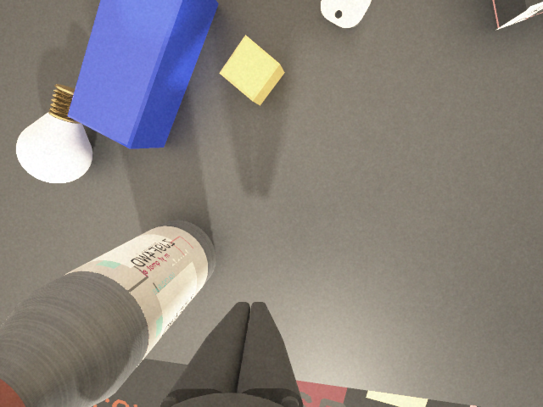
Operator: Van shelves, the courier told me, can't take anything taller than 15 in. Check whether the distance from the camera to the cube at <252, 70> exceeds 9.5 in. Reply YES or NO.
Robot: NO
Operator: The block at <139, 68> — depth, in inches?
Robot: 5.8 in
